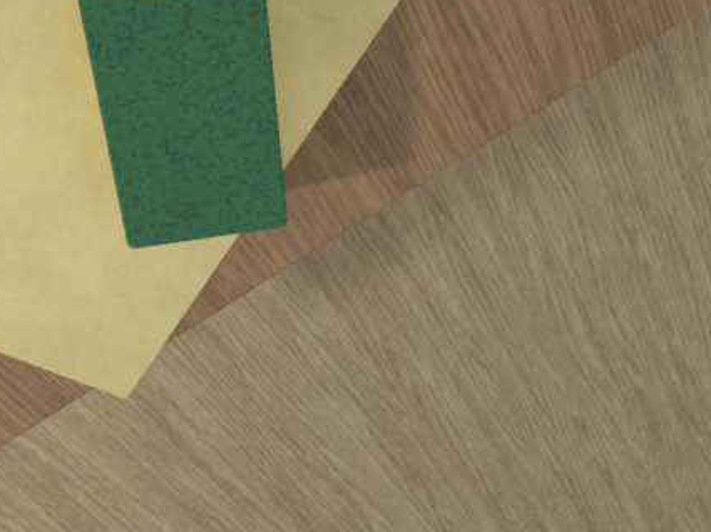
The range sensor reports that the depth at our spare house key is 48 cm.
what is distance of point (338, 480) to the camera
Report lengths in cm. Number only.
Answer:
128.6
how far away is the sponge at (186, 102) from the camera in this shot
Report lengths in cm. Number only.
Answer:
28.2
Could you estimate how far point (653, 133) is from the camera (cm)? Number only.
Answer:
113.9
